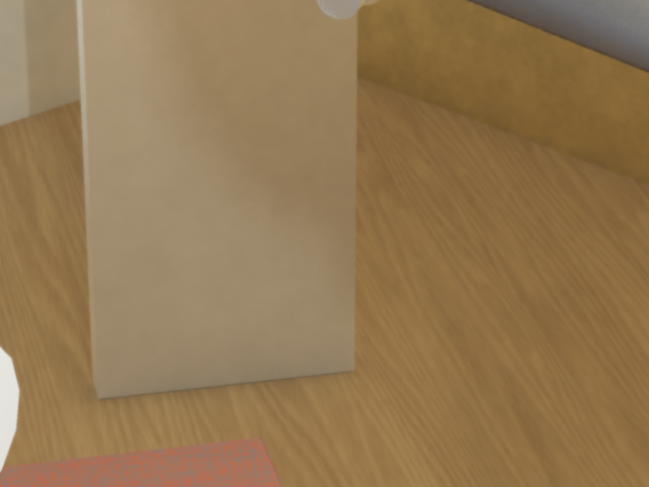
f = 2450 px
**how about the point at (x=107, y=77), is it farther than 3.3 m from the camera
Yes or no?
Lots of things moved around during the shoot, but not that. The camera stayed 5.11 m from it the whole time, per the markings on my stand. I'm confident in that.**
yes

